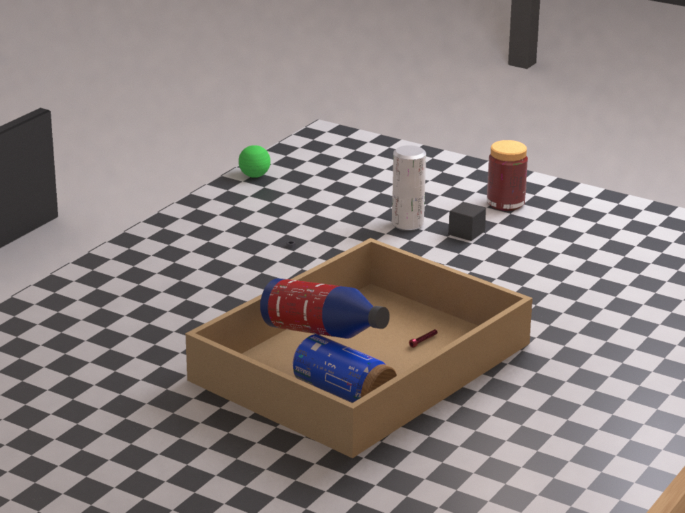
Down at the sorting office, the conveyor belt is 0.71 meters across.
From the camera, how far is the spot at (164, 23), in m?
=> About 5.67 meters from the camera.
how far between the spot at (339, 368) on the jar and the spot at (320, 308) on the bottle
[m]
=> About 0.09 meters apart.
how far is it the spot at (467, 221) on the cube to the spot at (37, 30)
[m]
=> They're about 3.13 meters apart.
